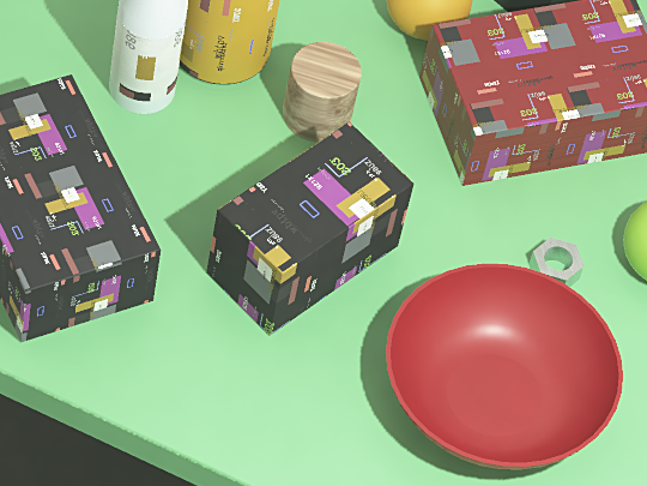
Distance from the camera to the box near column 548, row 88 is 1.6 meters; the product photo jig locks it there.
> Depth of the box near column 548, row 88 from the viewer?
1.6 meters.
